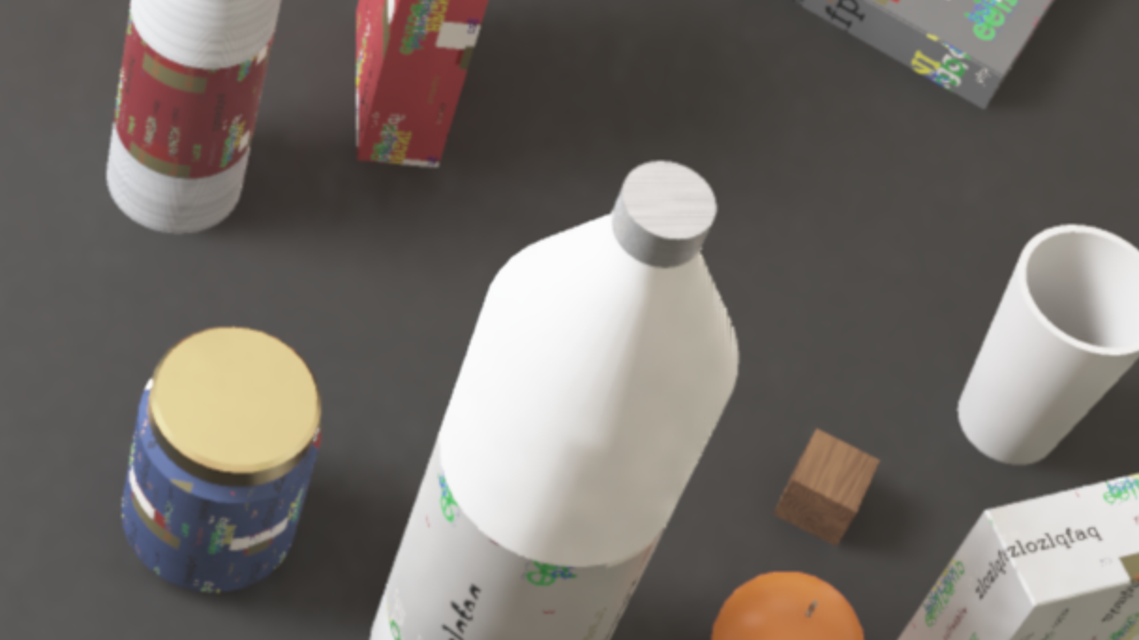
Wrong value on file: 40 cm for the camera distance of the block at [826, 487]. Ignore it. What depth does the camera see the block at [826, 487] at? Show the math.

Physical size: about 3.1 cm
Opposite edges: (794, 471), (861, 504)
Size in pixels = sqrt((861 - 794)^2 + (504 - 471)^2) = 75 px
Focal length: about 2720 px
Depth = focal length * physical size / size in pixels = 2720 * 3.1 / 75 = 112.4 cm
